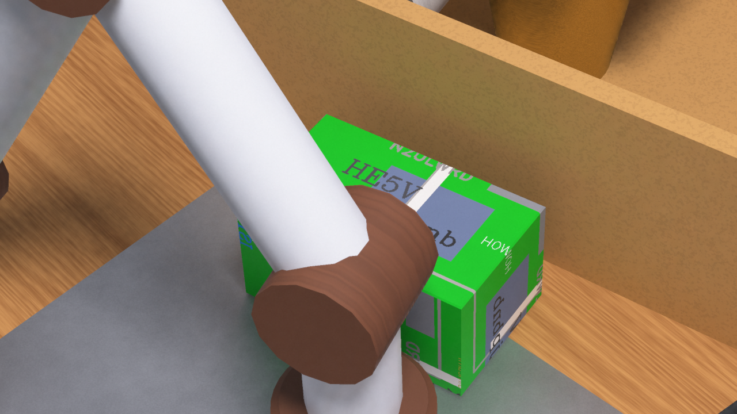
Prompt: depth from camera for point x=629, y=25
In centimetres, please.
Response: 105.2

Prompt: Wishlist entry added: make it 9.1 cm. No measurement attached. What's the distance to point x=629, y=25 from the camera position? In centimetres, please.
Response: 105.2

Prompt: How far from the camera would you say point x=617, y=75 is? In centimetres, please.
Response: 102.2

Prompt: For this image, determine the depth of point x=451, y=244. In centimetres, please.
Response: 85.1

